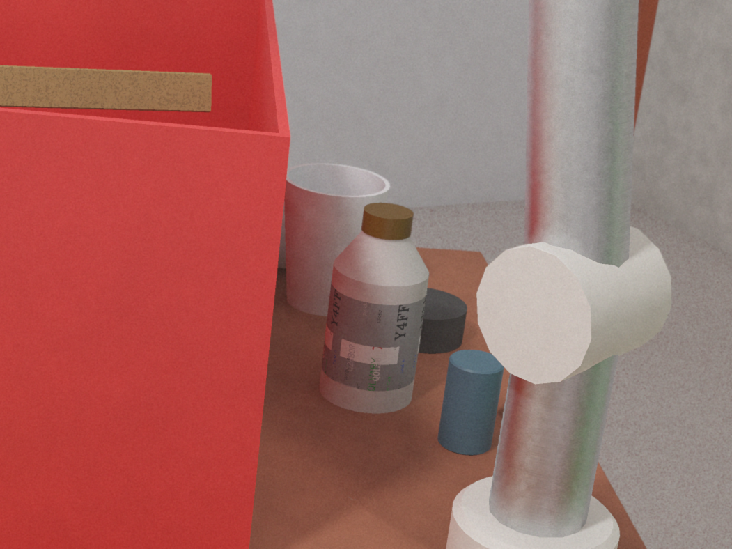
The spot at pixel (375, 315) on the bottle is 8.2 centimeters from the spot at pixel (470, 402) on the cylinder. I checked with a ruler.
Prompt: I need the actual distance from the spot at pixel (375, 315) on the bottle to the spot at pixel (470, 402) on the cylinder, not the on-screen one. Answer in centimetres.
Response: 8.2

